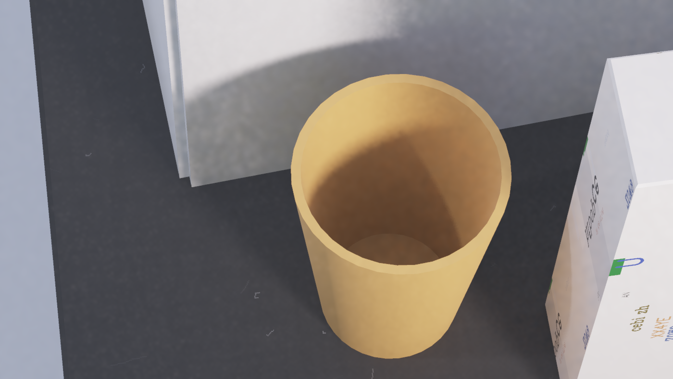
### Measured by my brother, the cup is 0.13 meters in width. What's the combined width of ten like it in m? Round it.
It works out to 1.3 meters.

